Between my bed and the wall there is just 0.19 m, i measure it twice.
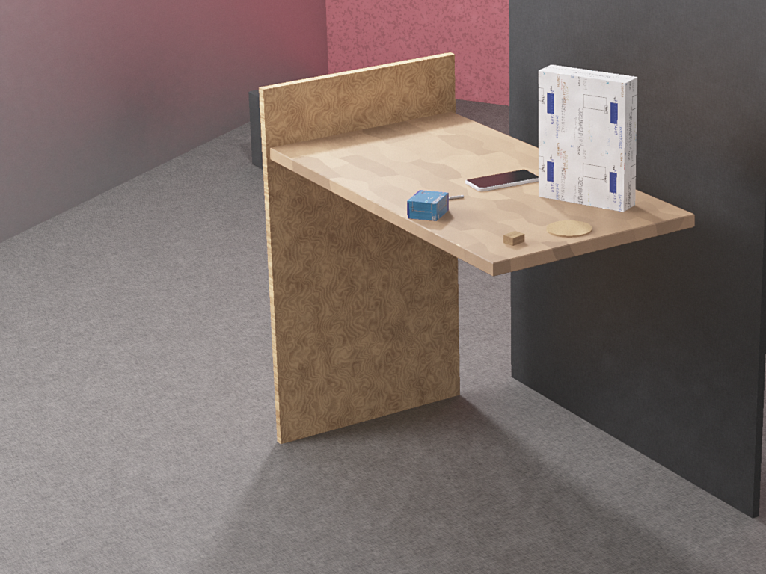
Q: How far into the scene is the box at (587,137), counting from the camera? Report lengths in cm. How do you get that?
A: Actual size ≈ 21.9 cm
Opposite edges: (538, 137), (635, 139)
Apparent size = sqrt((635 - 538)^2 + (139 - 137)^2) = 97 px
Focal length ≈ 2090 px
Distance = focal length * actual size / apparent size = 2090 * 21.9 / 97 = 471.9 cm
